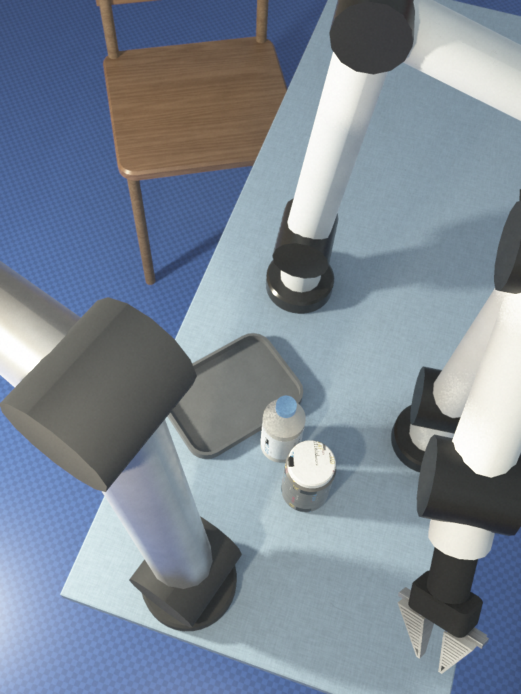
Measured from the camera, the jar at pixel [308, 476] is 1.041 m away.
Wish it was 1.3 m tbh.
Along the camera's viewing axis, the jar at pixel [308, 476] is 1.041 m out.
